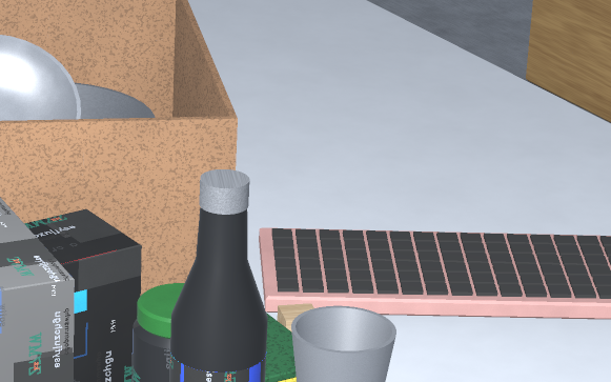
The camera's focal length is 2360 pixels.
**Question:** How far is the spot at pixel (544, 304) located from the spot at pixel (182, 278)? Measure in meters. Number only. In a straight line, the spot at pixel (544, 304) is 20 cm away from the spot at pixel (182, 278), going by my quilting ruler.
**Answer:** 0.2

